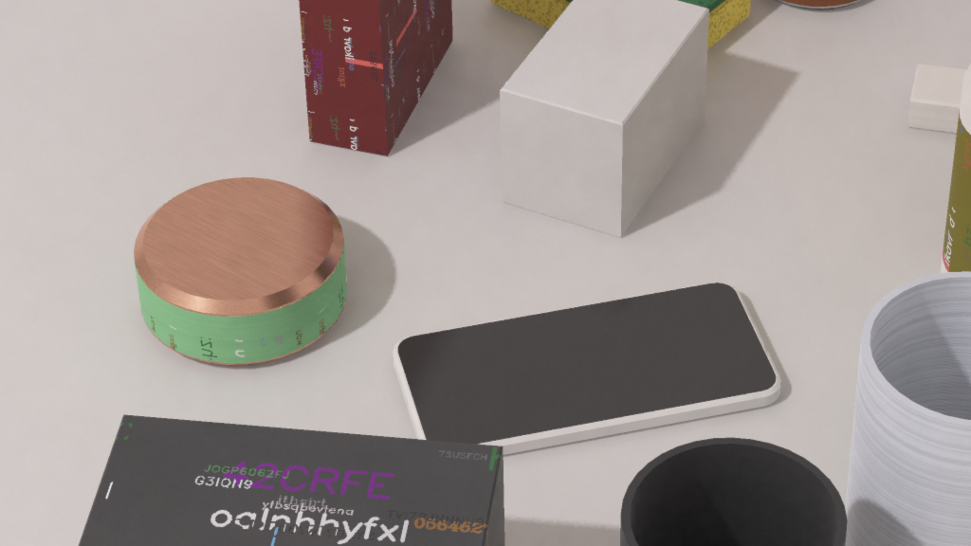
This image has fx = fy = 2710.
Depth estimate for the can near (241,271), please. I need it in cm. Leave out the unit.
108
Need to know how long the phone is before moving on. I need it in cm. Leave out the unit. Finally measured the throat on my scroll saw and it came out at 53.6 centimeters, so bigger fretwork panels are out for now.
14.6
